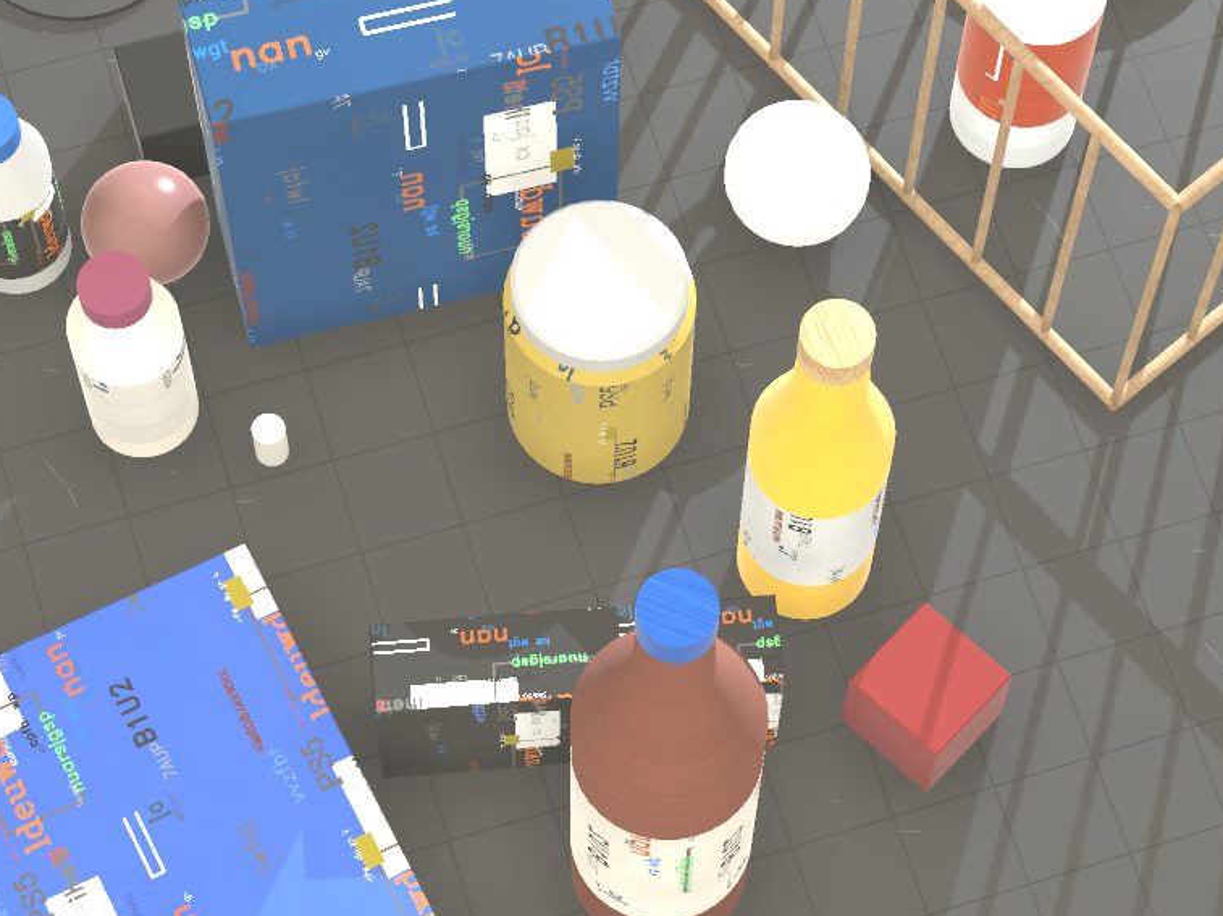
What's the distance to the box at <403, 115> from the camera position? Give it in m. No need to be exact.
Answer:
1.5 meters
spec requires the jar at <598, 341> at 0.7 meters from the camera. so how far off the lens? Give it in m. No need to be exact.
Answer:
1.6 meters
